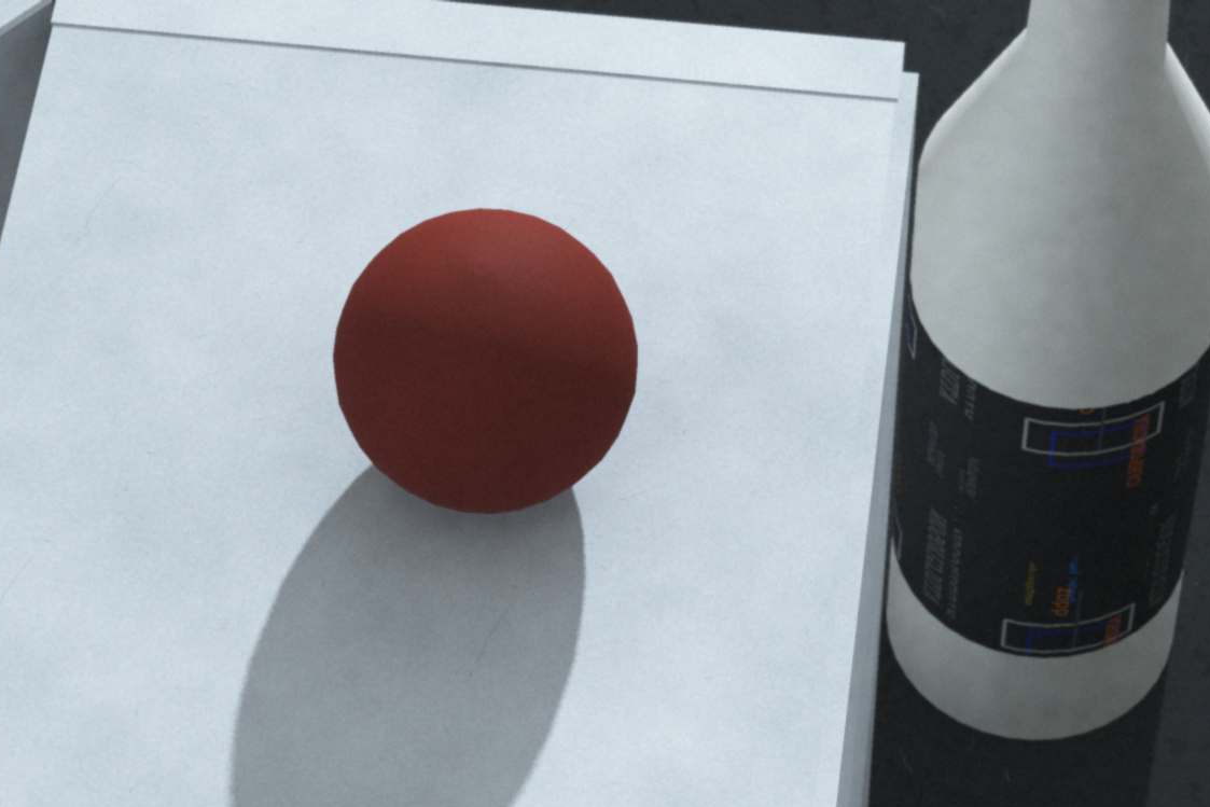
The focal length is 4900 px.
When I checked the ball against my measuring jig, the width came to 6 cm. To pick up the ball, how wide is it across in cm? 6
